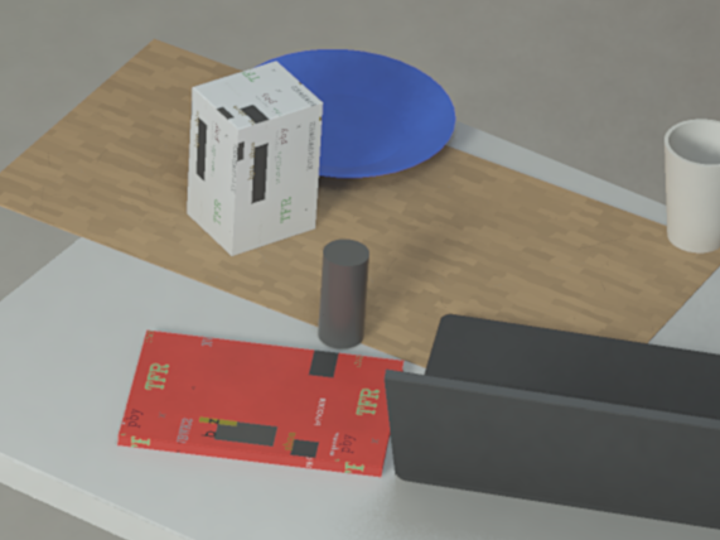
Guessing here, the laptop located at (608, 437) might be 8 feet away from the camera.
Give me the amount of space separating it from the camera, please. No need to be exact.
roughly 14 feet

